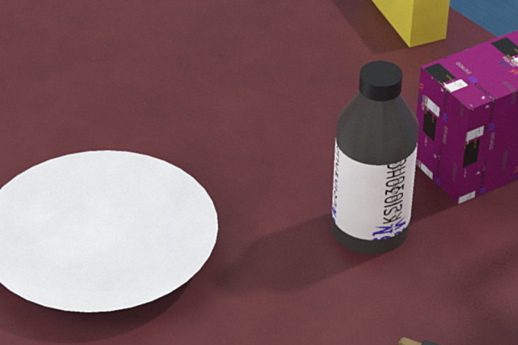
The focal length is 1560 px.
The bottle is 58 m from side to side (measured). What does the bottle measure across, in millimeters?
I think there's been a mix-up: it looks like 58 mm, not 58 m.

